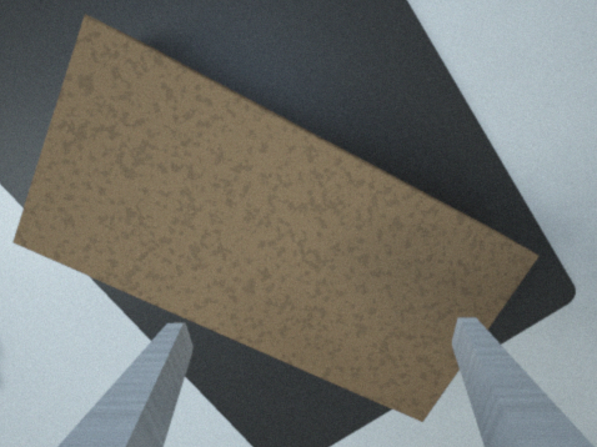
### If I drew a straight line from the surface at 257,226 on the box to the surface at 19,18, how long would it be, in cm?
18.3

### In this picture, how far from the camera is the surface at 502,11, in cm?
21.4

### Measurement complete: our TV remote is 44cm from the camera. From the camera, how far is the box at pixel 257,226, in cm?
19.6

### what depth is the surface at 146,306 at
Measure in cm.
26.9

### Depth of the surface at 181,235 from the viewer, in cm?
19.9

